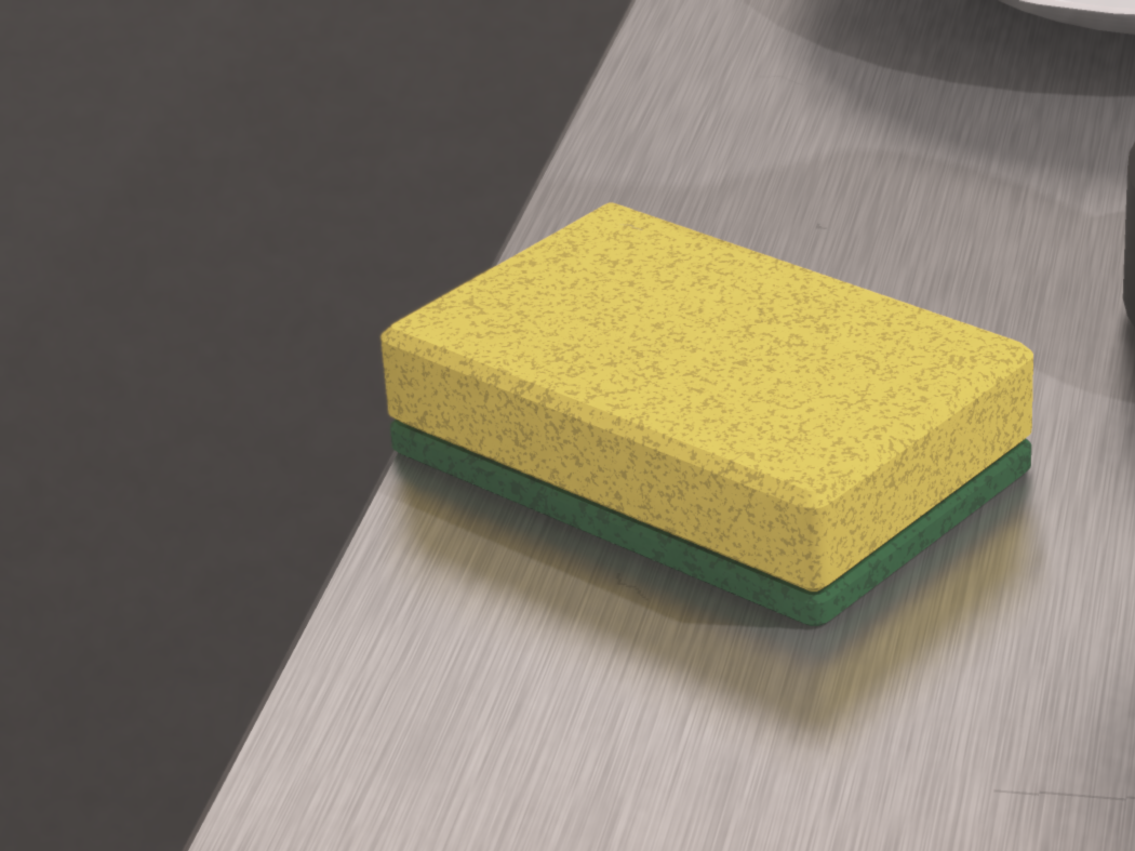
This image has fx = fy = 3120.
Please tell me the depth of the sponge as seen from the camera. 51.1cm
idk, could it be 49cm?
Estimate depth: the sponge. 51.1cm
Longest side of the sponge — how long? 10.3cm
